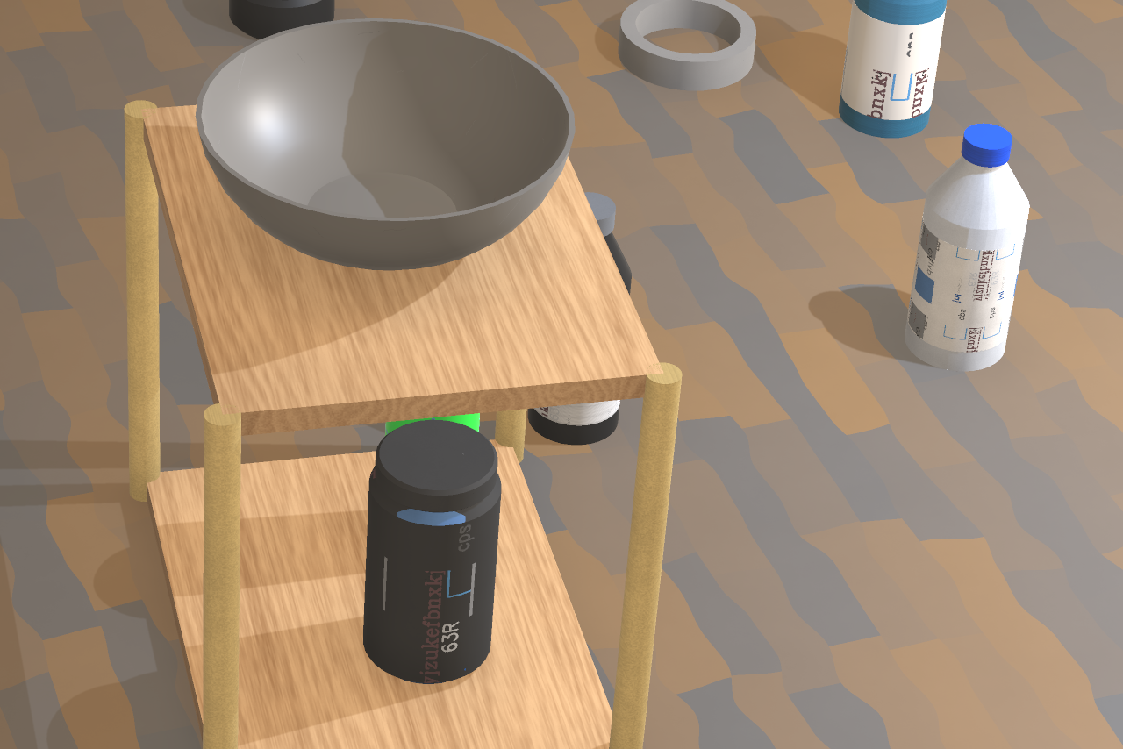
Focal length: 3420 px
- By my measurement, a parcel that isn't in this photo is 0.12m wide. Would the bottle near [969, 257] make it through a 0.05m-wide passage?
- No.
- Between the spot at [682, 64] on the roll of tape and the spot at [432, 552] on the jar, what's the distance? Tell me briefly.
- approx 0.69m
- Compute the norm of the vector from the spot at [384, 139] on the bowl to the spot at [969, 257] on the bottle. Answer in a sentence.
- They're about 0.46m apart.
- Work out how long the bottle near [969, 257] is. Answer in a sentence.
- It's about 0.16m long.
